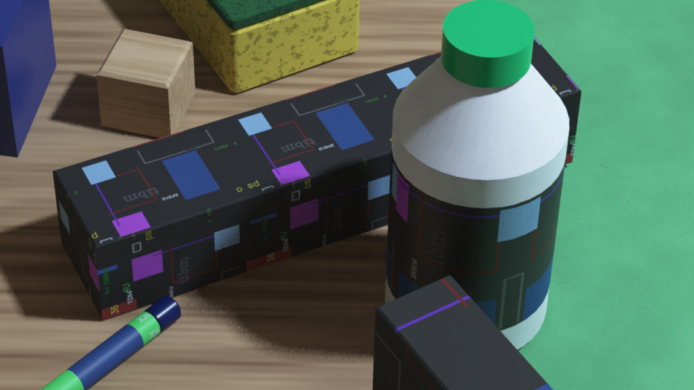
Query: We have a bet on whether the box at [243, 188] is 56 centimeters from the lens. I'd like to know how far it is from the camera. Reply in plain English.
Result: Close to 72.2 centimeters.
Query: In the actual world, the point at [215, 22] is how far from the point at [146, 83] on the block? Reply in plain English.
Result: Around 4.6 centimeters.
